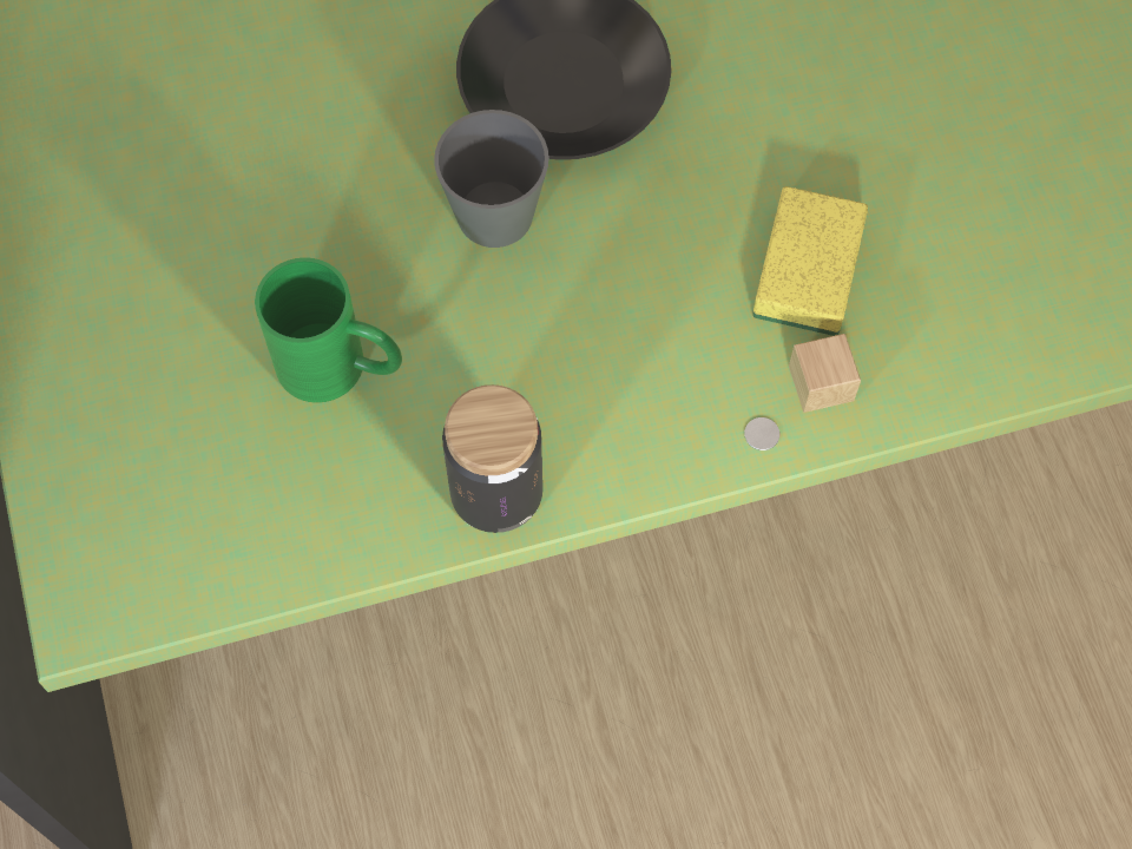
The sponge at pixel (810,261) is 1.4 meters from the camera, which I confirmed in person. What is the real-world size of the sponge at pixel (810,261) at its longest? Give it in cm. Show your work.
Depth ≈ 140.0 cm (given)
Edge pixels: (795, 327), (824, 194)
Apparent size = √((824 - 795)² + (327 - 194)²) = 136 px
Focal length ≈ 1930 px
Actual size = depth · apparent size / focal length = 140.0 · 136 / 1930 = 9.9 cm
